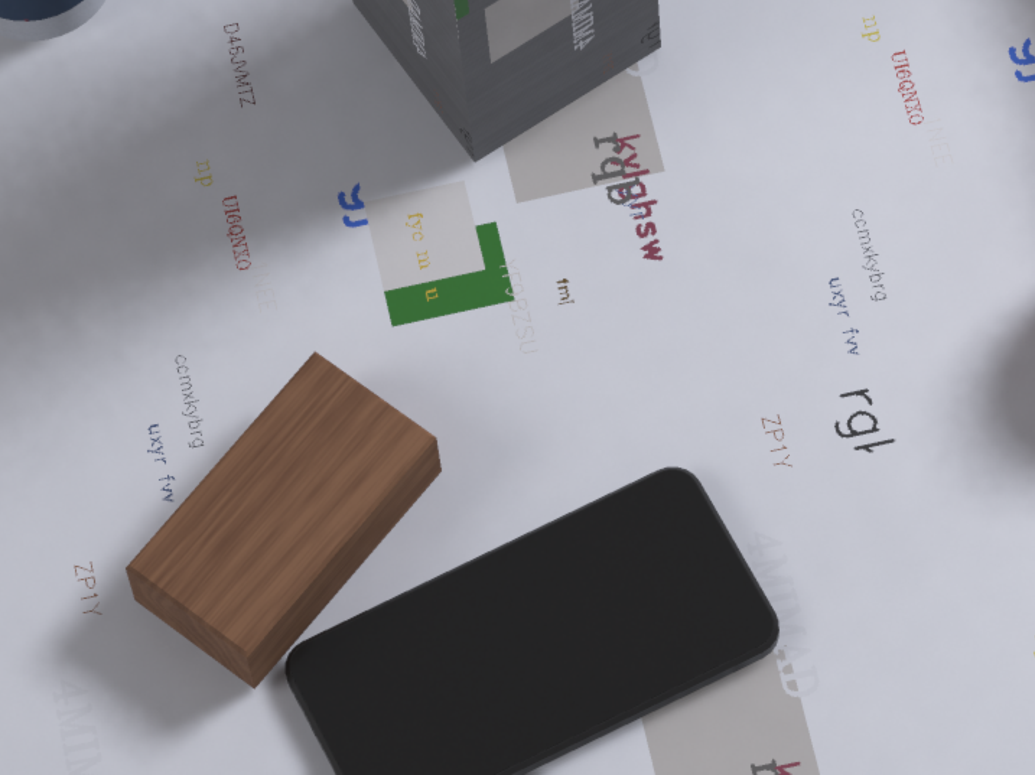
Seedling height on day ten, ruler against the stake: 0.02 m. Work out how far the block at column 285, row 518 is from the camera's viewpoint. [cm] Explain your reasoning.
Real span ≈ 5.7 cm
Endpoints: (219, 462), (351, 575)
Span in the image = sqrt((351 - 219)^2 + (575 - 462)^2) = 174 px
Focal length ≈ 5690 px
Depth = focal length * real span / span in the image = 5690 * 5.7 / 174 = 186.4 cm
